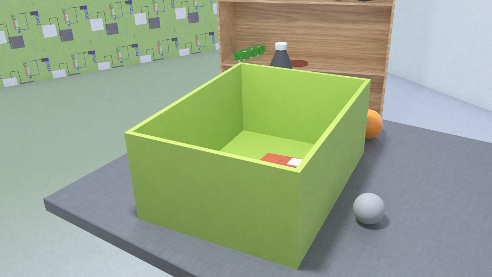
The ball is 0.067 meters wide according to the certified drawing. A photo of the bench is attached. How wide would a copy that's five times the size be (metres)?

0.335 meters

